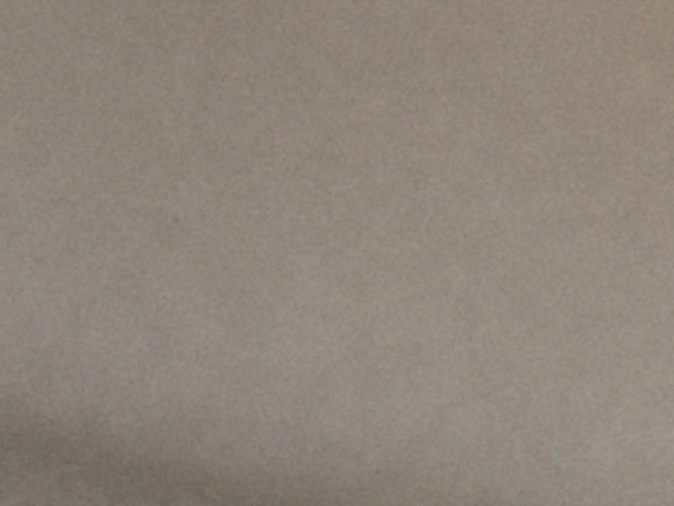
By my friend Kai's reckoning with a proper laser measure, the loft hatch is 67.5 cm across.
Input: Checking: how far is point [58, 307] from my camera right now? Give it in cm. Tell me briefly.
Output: Maybe 33.3 cm.
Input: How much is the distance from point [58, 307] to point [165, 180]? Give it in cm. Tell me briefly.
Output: Looks like 3.7 cm.
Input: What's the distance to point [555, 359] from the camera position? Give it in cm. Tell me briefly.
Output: About 29 cm from the camera.
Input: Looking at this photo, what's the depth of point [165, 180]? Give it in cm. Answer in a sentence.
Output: It's 30.7 cm away.
